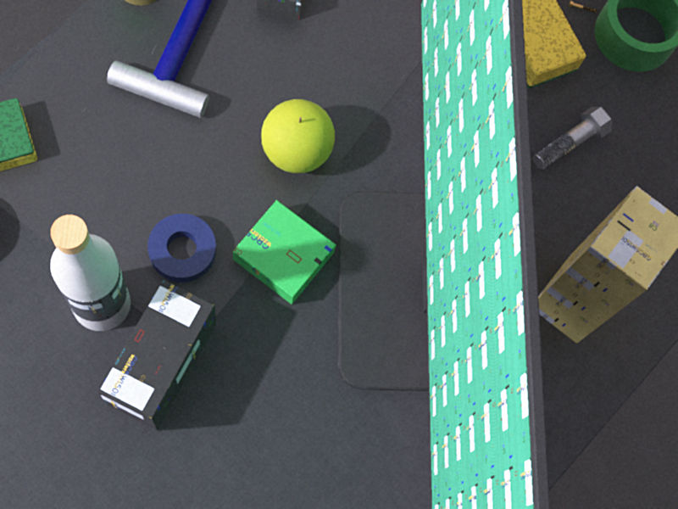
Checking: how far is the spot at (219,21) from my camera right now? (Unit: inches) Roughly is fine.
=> 49 inches.
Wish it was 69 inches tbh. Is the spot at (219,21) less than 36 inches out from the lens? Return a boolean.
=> False
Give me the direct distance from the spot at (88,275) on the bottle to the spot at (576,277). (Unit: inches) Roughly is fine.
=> 18 inches.
